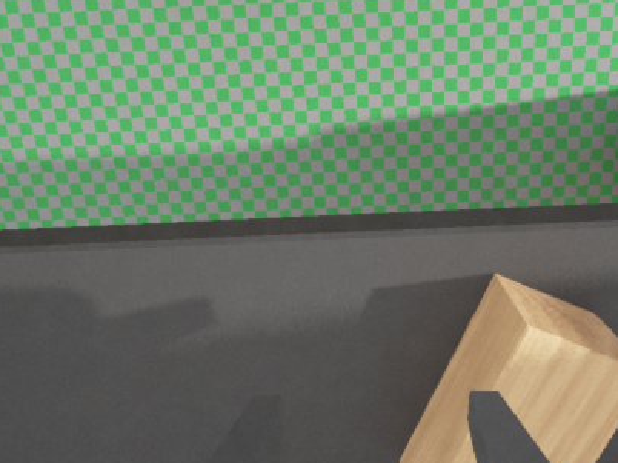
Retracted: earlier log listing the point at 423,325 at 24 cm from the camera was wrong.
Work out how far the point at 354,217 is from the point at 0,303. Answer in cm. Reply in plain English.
The point at 354,217 and the point at 0,303 are 13.3 cm apart.
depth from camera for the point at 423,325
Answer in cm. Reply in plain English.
The z-distance from the camera to the point at 423,325 is 19.7 cm.
